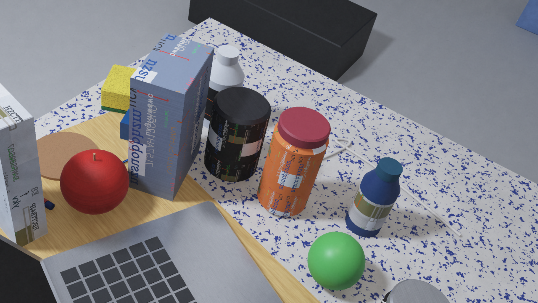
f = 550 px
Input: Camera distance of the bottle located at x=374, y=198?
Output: approximately 66.4 cm
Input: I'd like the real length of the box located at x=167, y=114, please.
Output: approximately 19.8 cm
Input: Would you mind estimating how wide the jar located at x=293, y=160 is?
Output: approximately 6.4 cm
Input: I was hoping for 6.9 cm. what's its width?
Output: approximately 6.4 cm
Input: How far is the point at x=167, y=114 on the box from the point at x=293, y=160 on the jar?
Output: approximately 15.3 cm
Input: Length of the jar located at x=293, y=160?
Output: approximately 14.4 cm
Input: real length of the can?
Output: approximately 12.6 cm
